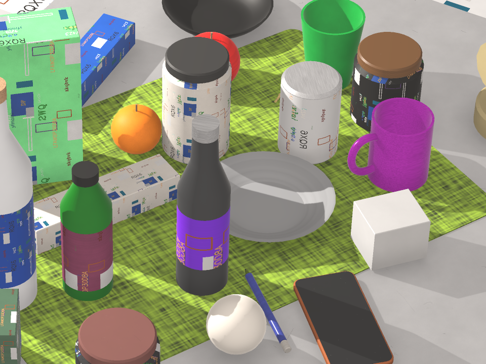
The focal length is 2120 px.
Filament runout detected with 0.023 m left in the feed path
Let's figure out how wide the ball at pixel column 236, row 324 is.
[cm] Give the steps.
Distance: about 232.4 cm
Edge pixels: (215, 303), (257, 345)
Size in the image = sqrt((257 - 215)^2 + (345 - 303)^2) = 59 px
Actual size = distance * size in the image / focal length = 232.4 * 59 / 2120 = 6.5 cm
